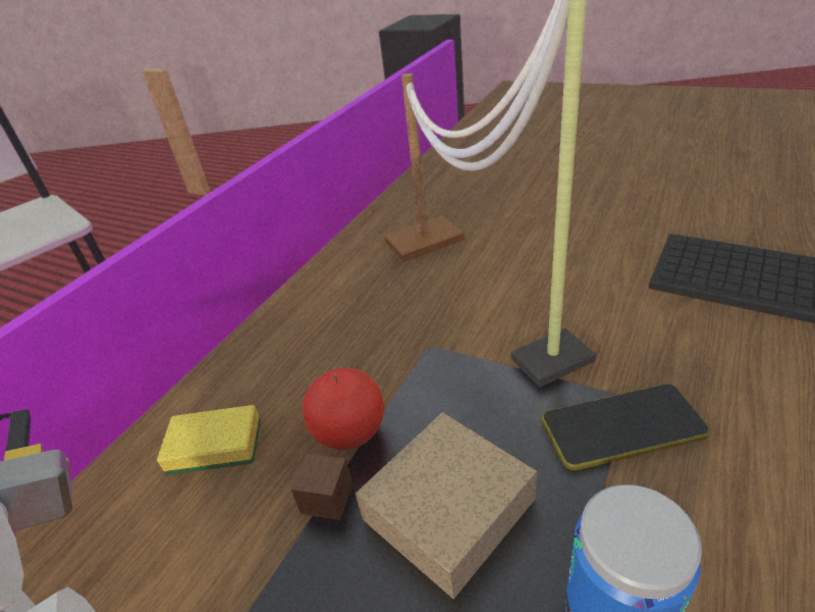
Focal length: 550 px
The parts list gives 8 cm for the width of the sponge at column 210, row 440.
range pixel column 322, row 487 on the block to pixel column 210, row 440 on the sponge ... 19 cm
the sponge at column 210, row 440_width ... 8 cm
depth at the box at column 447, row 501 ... 59 cm
